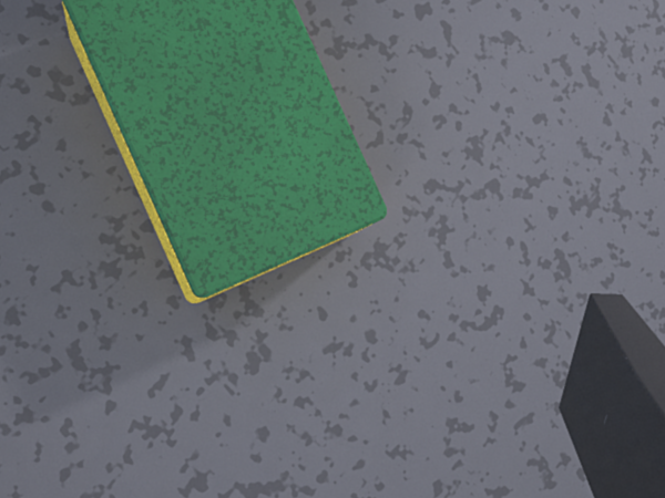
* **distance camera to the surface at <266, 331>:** 9 inches.
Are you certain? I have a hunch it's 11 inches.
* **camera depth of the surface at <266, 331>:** 9 inches.
